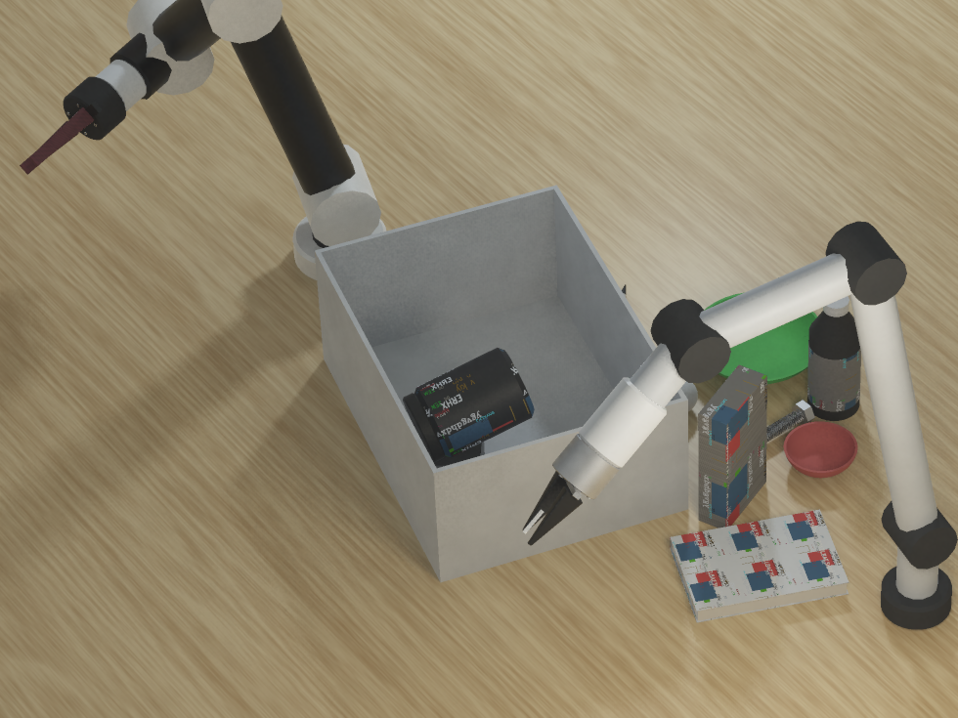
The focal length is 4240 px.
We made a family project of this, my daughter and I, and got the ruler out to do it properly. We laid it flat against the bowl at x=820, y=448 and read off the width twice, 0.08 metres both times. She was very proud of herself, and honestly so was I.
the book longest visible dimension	0.17 metres
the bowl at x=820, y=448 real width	0.08 metres
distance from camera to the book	4.55 metres
